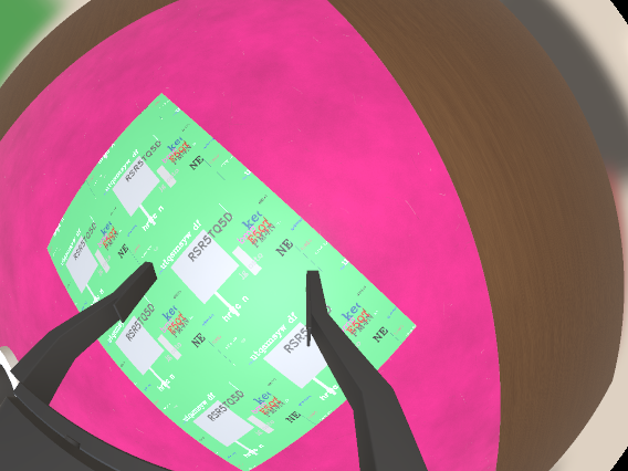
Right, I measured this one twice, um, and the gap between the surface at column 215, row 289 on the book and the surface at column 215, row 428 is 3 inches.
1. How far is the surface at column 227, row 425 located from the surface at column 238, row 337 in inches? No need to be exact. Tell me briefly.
It comes to 2 inches.
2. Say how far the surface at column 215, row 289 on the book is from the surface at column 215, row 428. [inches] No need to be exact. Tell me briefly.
I get 3 inches.
